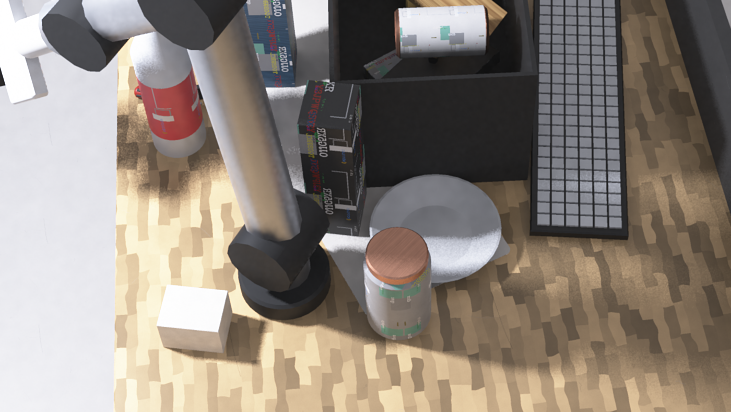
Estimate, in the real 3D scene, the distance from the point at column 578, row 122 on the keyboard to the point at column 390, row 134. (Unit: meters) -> 0.3 m
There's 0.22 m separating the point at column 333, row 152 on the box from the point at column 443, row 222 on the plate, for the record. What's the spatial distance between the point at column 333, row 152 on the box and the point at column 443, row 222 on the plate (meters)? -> 0.22 m
